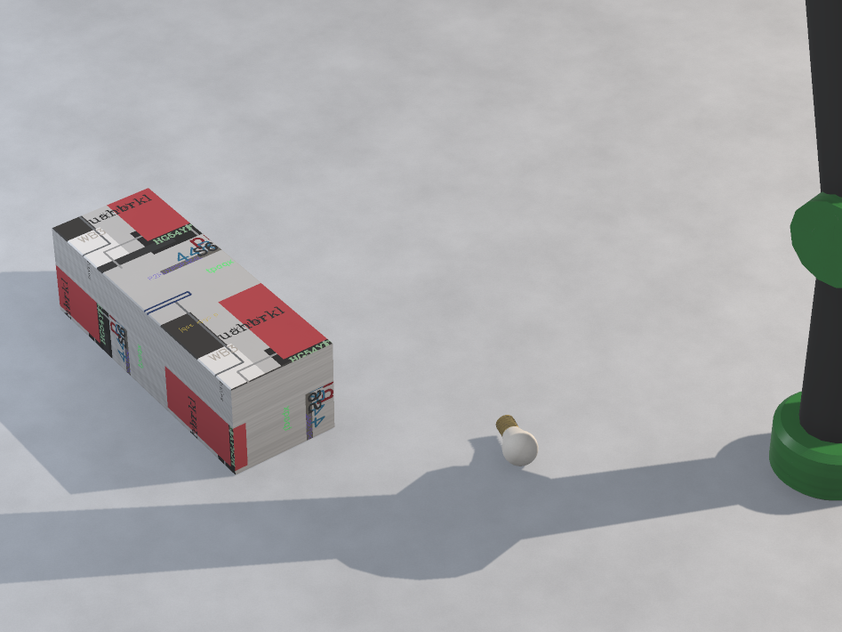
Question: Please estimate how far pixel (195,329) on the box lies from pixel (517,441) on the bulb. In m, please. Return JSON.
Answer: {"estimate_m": 0.2}

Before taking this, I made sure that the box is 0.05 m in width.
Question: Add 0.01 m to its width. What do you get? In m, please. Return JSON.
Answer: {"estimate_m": 0.06}

